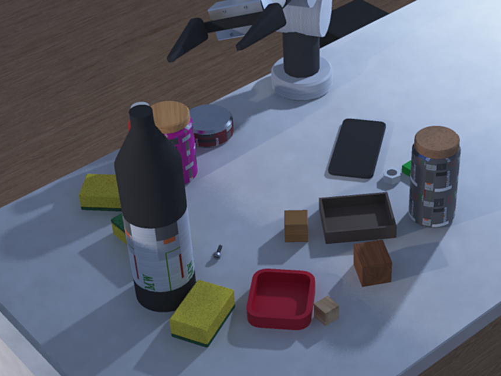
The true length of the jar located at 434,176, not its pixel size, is 0.15 m.
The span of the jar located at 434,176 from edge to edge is 0.07 m.
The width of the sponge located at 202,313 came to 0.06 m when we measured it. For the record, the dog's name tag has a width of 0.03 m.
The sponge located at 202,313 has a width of 0.06 m.
